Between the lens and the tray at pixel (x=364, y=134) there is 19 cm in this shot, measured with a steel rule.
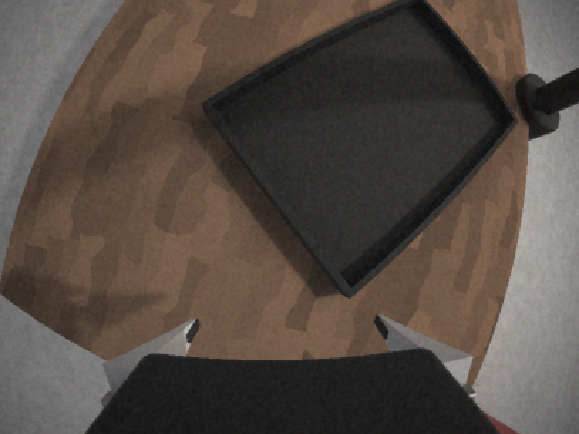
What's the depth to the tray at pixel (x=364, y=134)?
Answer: 19 cm
